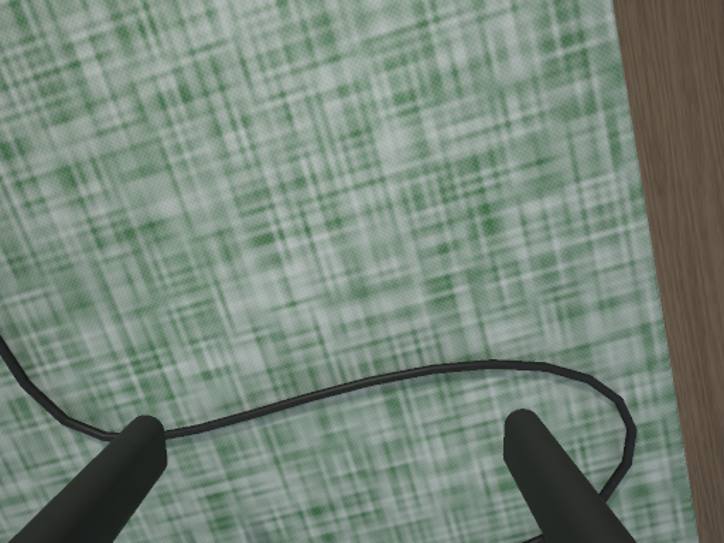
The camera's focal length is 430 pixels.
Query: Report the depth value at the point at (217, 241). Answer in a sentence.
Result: The depth of the point at (217, 241) is 15.8 cm.
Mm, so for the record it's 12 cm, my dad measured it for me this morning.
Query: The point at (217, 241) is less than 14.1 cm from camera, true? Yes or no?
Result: yes
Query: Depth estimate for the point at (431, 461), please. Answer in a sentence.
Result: The z-distance from the camera to the point at (431, 461) is 13.3 cm.
